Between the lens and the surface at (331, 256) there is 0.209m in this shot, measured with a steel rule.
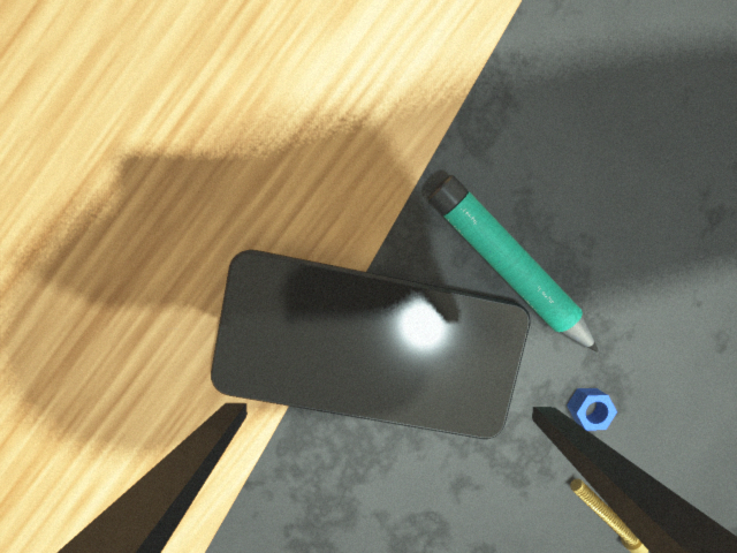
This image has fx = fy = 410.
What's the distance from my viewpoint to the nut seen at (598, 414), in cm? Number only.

22.3

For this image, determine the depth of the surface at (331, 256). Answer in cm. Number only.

20.9

